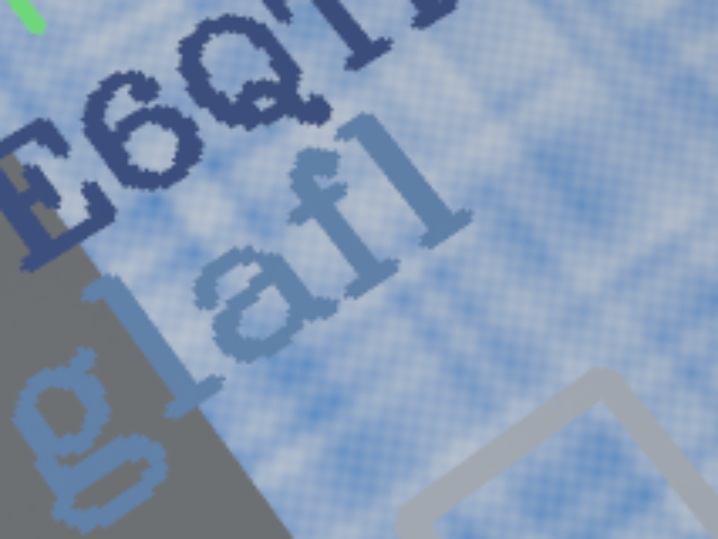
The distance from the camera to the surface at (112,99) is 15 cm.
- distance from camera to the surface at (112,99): 15 cm.
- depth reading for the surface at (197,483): 13.3 cm.
